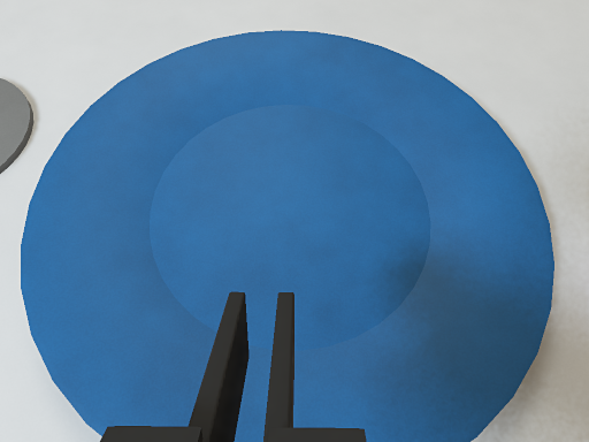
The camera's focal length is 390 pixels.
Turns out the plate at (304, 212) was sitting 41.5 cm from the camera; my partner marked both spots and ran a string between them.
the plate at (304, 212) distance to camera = 41.5 cm
